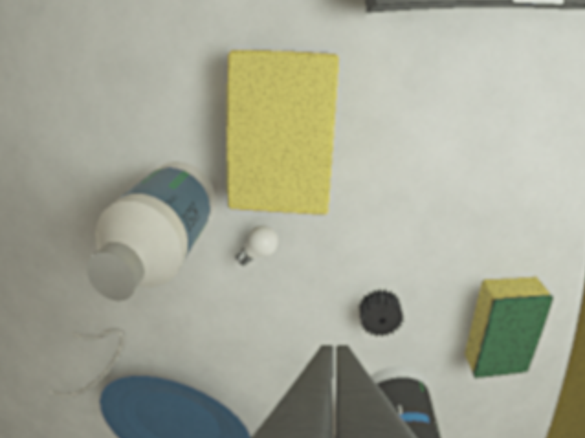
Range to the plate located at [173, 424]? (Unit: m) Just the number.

0.425

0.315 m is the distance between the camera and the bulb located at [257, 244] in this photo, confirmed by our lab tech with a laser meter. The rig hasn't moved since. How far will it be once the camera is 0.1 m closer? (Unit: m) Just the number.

0.215

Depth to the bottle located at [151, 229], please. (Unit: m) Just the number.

0.234

